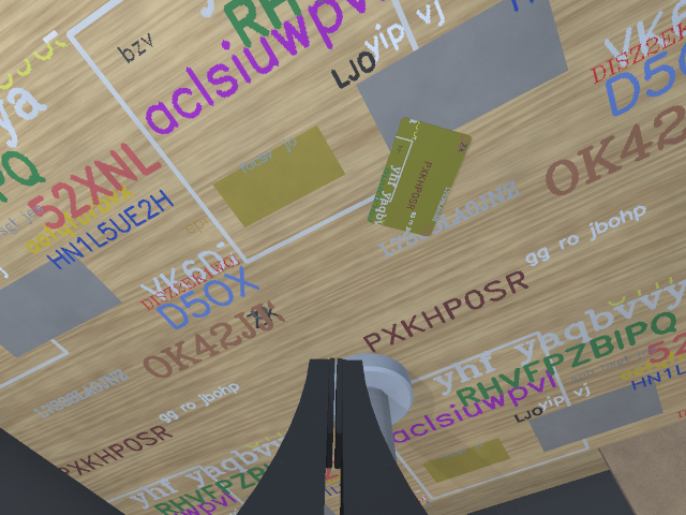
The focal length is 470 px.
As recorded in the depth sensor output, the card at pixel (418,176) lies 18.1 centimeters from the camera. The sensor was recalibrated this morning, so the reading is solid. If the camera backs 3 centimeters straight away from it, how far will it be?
21.1 centimeters
